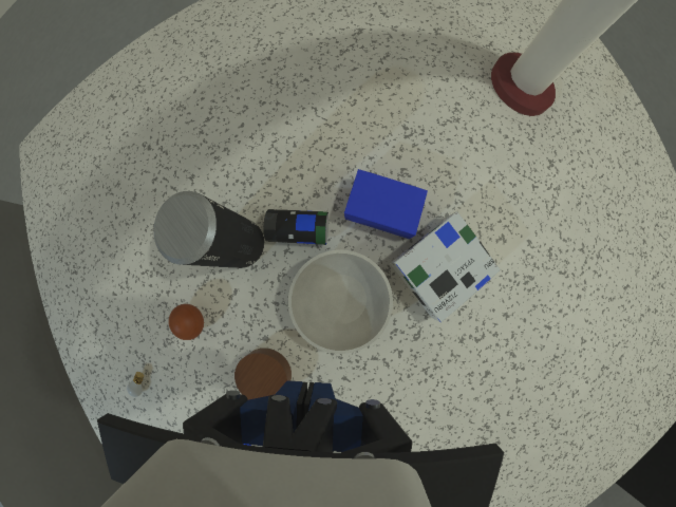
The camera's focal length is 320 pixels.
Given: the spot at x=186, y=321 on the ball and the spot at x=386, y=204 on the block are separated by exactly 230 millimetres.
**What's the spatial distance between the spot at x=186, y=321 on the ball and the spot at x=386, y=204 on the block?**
230 millimetres

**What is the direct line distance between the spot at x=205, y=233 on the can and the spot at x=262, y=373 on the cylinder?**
about 168 millimetres

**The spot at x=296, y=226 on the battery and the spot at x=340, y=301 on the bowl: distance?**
about 88 millimetres

